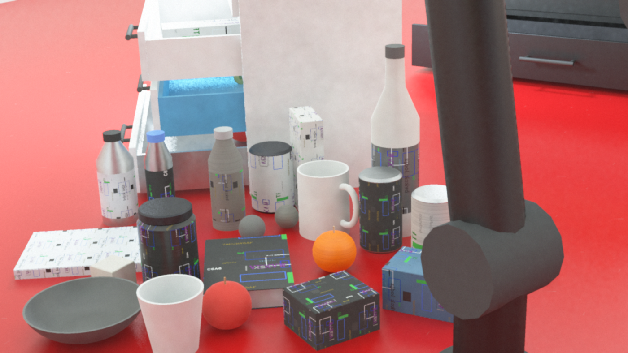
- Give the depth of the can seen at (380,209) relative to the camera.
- About 54.3 in
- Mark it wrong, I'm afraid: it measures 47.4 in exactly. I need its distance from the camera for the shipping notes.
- 47.4 in
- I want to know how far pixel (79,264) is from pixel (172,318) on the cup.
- About 11.1 in
